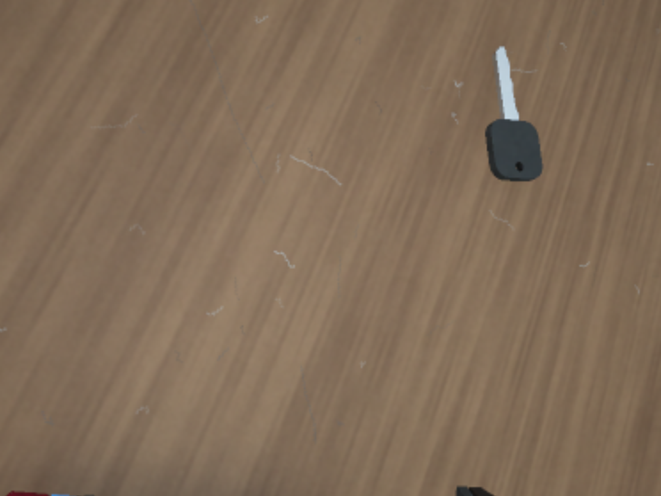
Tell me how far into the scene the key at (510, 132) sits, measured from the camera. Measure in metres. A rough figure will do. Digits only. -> 0.24
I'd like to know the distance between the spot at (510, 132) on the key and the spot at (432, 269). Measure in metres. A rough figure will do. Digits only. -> 0.07
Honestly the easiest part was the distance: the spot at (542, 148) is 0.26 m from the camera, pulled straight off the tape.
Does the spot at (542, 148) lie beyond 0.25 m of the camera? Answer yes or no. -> yes
